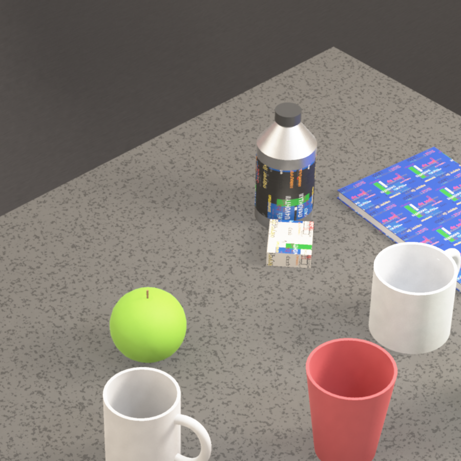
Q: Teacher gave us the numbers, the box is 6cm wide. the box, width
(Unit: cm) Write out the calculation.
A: Physical span: about 6.0 cm, as given
Answer: 6.0 cm
